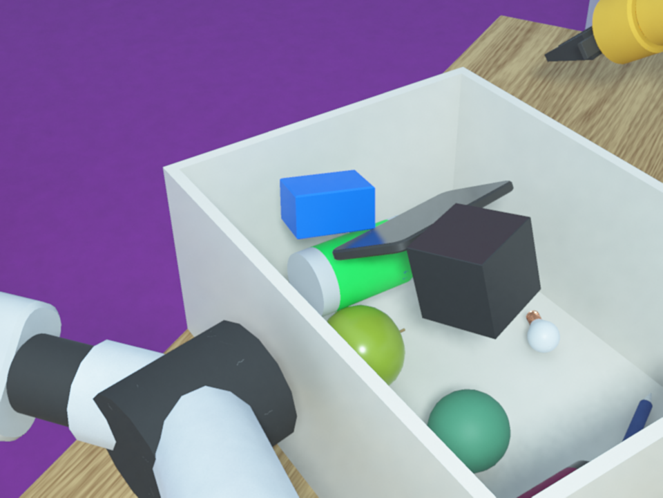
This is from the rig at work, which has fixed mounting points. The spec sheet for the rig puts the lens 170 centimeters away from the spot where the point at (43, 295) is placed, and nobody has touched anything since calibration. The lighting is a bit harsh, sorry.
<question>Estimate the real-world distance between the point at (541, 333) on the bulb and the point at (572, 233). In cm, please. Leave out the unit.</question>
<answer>6.7</answer>
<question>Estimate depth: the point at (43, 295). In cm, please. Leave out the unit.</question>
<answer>170</answer>
